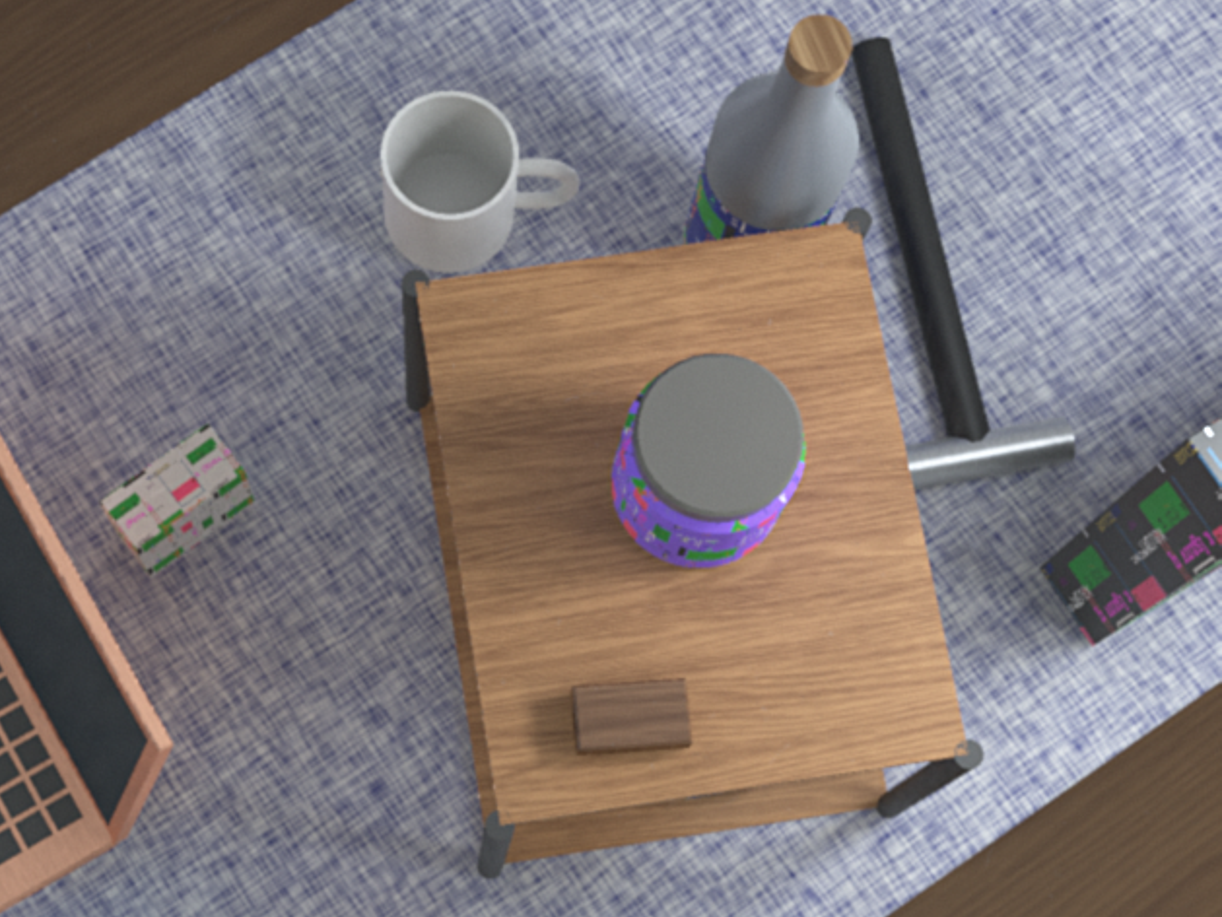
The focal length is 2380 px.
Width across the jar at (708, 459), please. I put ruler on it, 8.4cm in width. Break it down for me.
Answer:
Real size = 8.4 cm (as stated)
No estimate is needed, so the answer is 8.4 cm.
